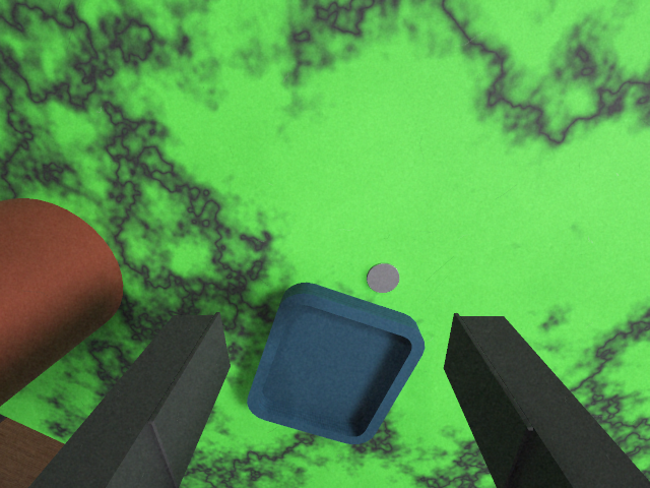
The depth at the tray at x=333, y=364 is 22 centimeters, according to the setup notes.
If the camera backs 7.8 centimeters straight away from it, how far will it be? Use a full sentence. Going by the figure you gave, it's 29.8 centimeters.
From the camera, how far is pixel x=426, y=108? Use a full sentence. Pixel x=426, y=108 sits 16 centimeters from the camera.
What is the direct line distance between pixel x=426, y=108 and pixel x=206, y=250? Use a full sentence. The segment joining pixel x=426, y=108 and pixel x=206, y=250 has a length of 16.4 centimeters.
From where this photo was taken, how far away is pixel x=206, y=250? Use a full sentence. Along the camera's viewing axis, pixel x=206, y=250 is 19.5 centimeters out.
